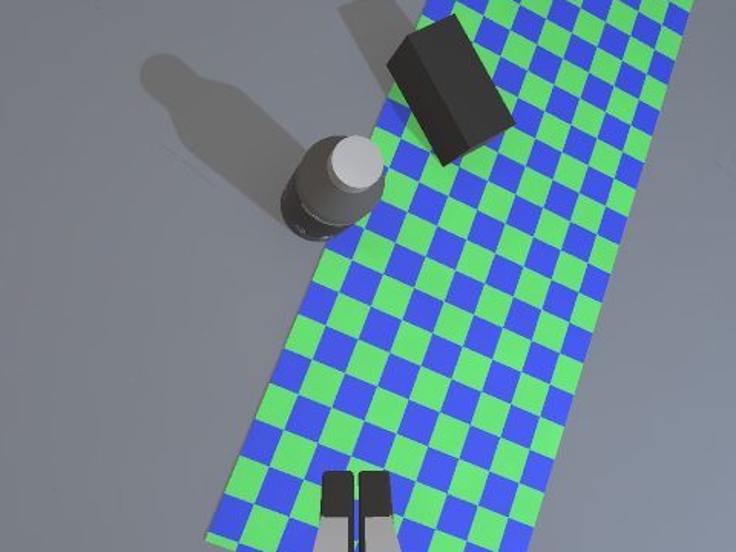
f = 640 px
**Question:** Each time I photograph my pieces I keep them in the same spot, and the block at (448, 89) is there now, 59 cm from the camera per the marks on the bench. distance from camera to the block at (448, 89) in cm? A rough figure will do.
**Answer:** 59

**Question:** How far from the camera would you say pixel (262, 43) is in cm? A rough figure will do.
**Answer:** 62

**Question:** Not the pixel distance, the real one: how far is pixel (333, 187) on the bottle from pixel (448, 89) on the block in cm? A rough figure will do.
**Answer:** 18

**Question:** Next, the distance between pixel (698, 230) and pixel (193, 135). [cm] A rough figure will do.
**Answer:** 56

